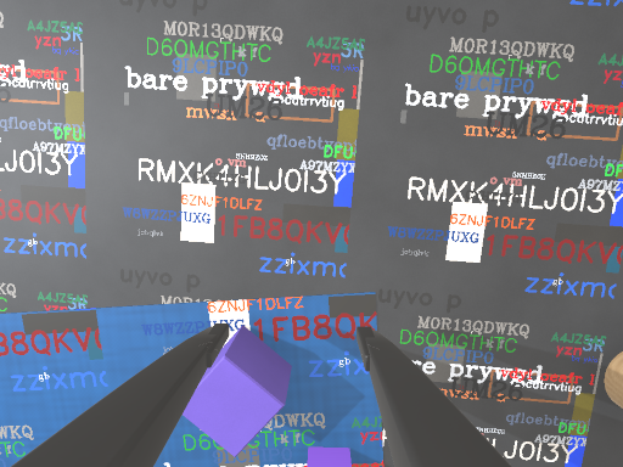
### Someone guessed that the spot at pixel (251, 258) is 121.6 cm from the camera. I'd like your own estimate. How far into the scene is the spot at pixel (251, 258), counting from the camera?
~20.6 cm

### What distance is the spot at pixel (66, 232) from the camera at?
~20.8 cm

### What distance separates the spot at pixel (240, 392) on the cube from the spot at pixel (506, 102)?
~21.7 cm

